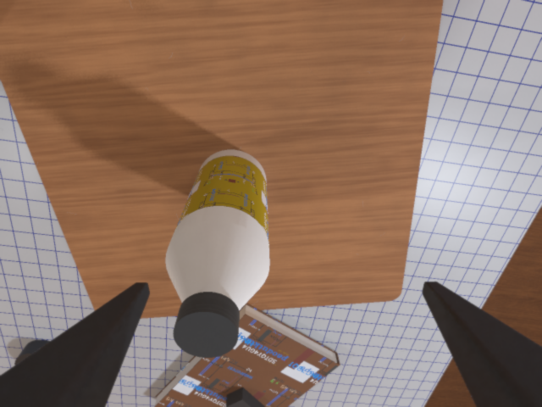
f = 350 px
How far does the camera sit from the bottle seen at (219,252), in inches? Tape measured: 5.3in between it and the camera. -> 5.3
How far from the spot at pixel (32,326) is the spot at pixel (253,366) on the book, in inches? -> 7.4
